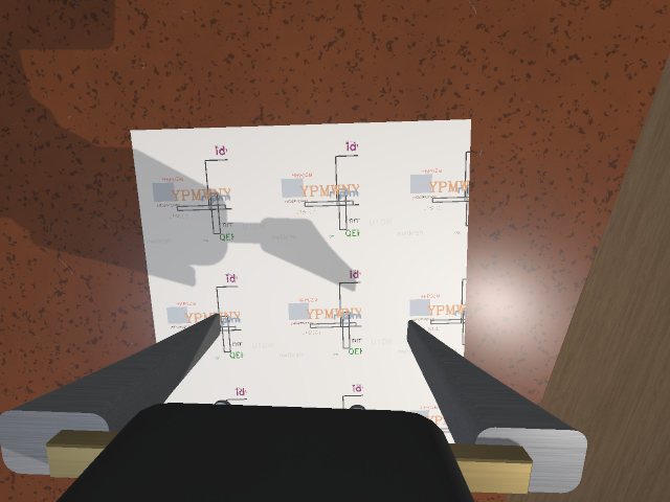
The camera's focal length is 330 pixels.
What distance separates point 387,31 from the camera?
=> 0.194 metres from the camera.
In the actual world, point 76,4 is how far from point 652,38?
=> The distance is about 0.34 metres.
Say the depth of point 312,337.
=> Estimated at 0.223 metres.
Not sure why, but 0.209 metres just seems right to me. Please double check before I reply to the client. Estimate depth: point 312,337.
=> Point 312,337 sits about 0.223 metres away.
